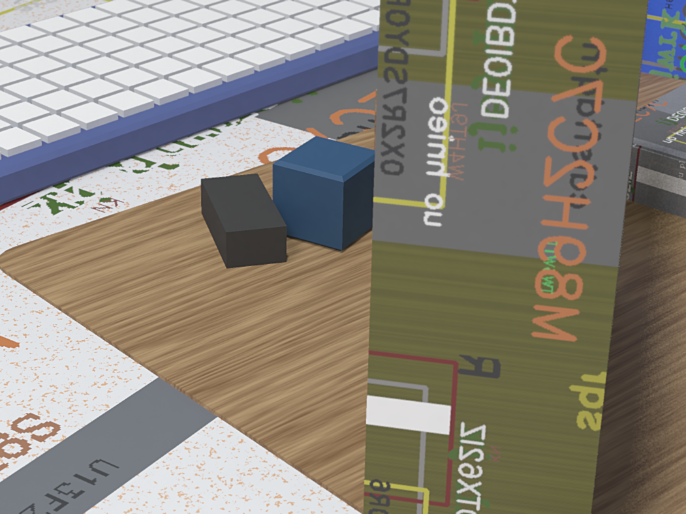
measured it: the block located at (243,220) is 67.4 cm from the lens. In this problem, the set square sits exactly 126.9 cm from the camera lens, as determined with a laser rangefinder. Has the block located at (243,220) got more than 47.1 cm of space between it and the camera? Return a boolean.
True
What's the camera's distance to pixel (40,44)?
85.7 cm.
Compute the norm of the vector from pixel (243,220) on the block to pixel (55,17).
27.7 cm.
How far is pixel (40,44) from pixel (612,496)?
45.1 cm.
